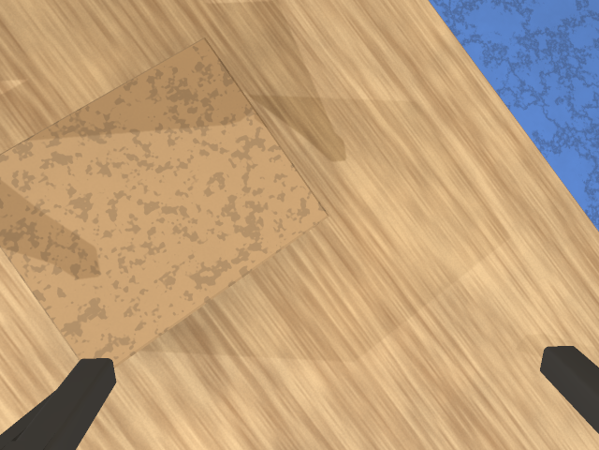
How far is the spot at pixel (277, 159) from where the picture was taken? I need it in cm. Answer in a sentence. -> The spot at pixel (277, 159) has a depth from the camera of 14.7 cm.
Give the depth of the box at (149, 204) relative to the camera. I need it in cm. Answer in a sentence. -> Seen from the camera, the box at (149, 204) lies at a depth of 13.9 cm.
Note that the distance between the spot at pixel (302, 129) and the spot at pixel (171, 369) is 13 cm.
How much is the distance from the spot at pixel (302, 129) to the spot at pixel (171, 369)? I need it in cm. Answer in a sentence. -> A string stretched from the spot at pixel (302, 129) to the spot at pixel (171, 369) would measure 13 cm.
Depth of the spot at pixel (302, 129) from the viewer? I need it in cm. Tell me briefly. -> The depth of the spot at pixel (302, 129) is 20.3 cm.
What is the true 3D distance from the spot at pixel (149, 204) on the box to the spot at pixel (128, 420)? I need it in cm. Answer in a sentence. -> The Euclidean distance from the spot at pixel (149, 204) on the box to the spot at pixel (128, 420) measures 10.4 cm.
